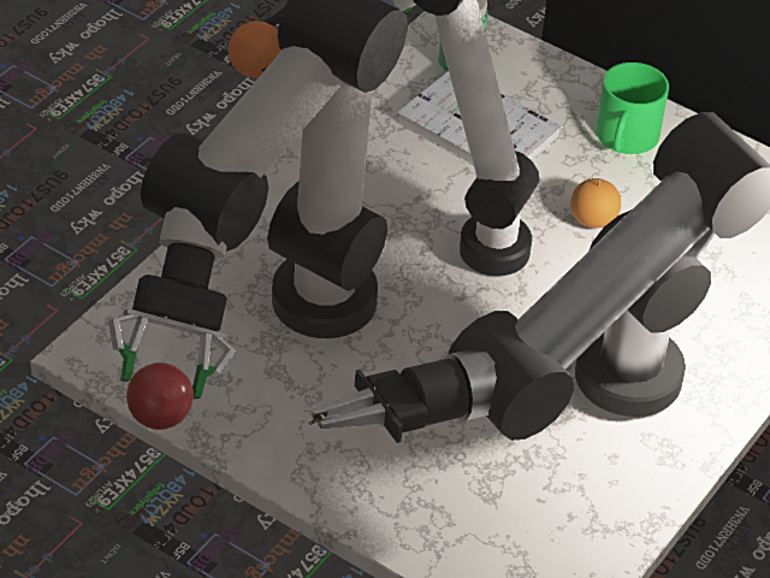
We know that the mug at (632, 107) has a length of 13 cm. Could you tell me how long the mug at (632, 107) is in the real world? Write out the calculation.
Physical size = 13.0 cm (given)
So the length is 13.0 cm.
